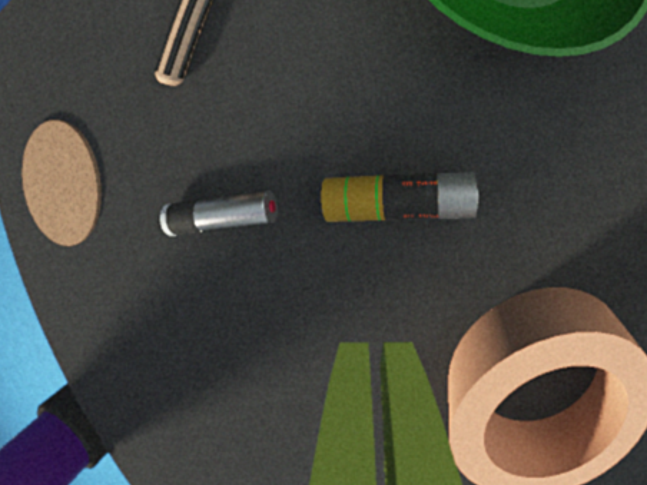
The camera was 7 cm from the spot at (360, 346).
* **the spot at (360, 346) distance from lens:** 7 cm
